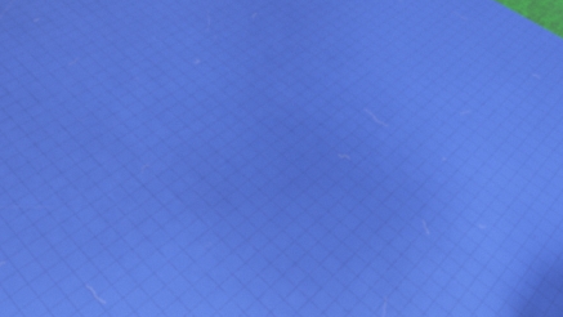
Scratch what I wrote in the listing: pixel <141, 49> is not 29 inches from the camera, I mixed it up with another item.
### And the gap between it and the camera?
13.9 inches.

